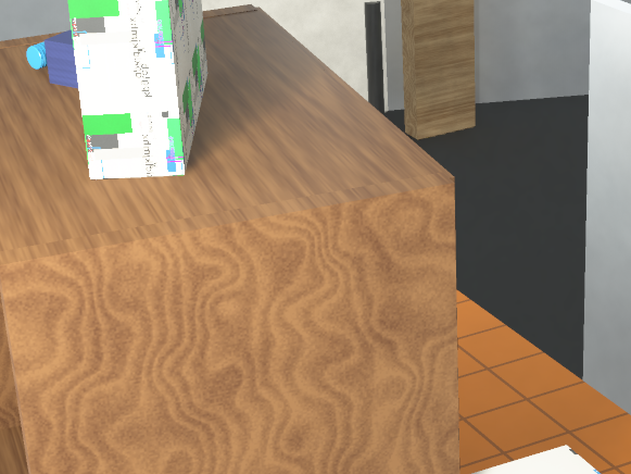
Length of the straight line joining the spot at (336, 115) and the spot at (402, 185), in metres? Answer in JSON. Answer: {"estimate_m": 0.118}
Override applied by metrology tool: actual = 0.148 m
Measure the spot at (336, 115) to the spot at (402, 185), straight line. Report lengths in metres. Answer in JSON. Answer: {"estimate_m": 0.148}
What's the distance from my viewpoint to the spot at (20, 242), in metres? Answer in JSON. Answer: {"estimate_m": 0.985}
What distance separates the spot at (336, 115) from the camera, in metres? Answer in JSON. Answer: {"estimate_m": 1.165}
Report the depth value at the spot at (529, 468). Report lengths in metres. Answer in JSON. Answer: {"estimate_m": 1.167}
